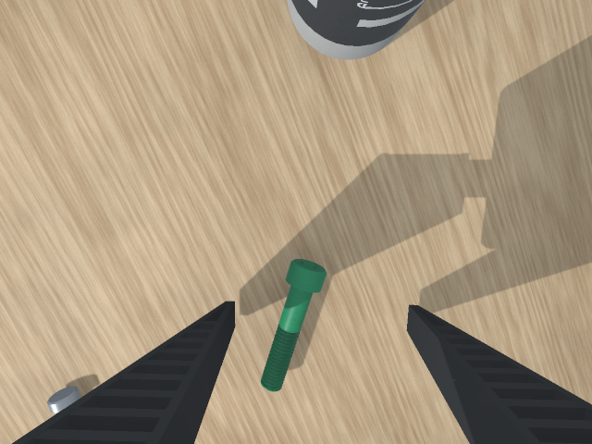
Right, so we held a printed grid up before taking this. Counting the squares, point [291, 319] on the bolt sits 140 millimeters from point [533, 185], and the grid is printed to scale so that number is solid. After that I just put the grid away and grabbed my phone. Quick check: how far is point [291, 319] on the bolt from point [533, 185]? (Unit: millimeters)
140

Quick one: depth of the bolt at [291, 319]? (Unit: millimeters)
163

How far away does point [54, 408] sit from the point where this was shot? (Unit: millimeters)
171

